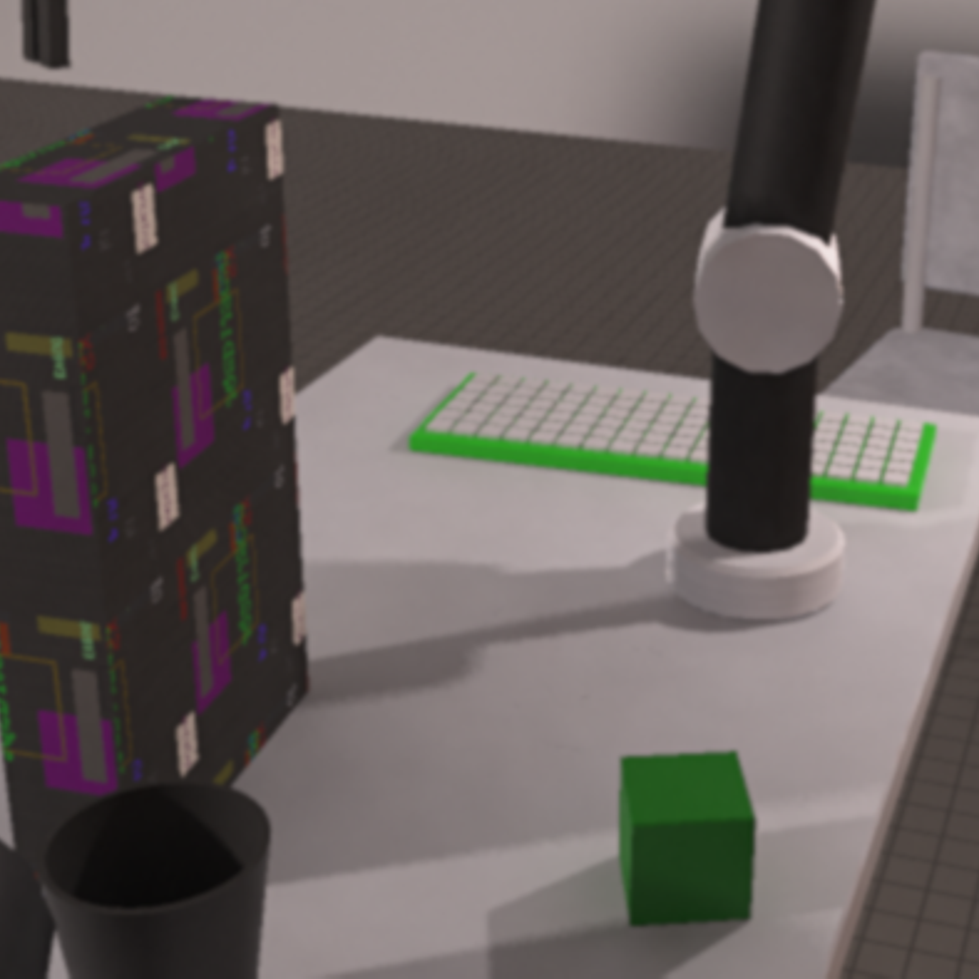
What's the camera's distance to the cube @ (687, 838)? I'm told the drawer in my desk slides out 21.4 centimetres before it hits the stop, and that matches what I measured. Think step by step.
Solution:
Actual size ≈ 5.8 cm
Endpoints: (618, 841), (752, 835)
Size in pixels = √((752 - 618)² + (841 - 835)²) = 134 px
Focal length ≈ 1800 px
Distance from the camera = focal length × actual size / size in pixels = 1800 × 5.8 / 134 = 77.9 cm
